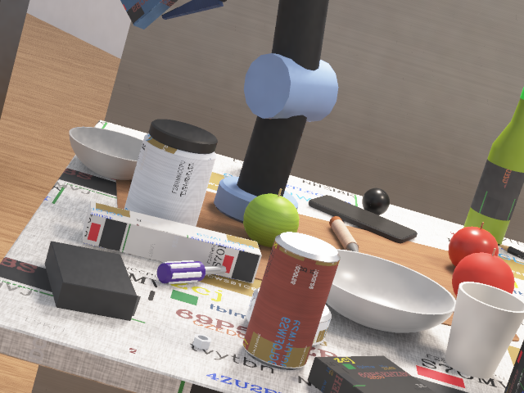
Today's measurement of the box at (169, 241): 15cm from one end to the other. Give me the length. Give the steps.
Real size = 15.0 cm, as given
Answer: 15.0 cm
